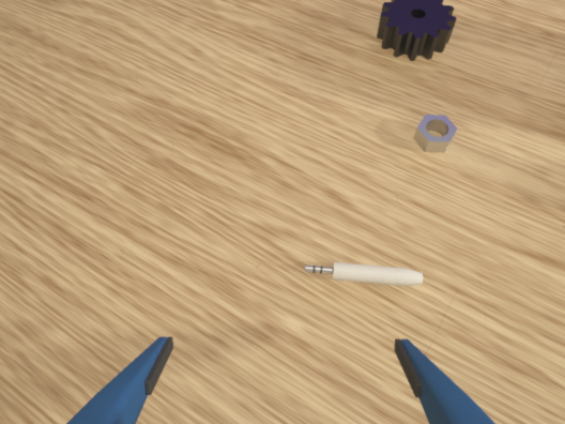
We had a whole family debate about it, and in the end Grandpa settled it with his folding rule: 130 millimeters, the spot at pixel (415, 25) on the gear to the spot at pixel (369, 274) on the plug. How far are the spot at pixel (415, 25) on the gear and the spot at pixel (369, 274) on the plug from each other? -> 130 millimeters
